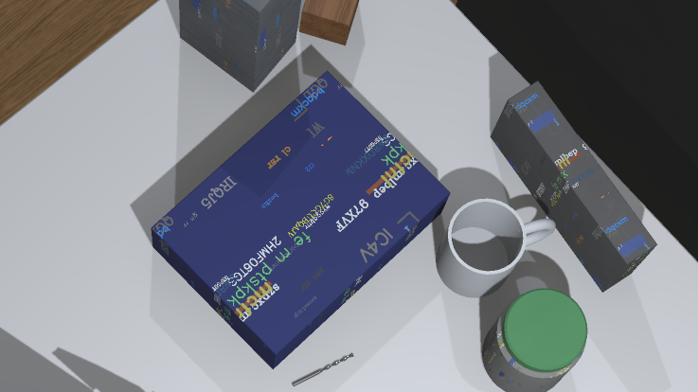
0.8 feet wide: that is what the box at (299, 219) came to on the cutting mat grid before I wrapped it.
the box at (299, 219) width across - 0.8 feet
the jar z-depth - 5 feet
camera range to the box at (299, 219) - 5.2 feet
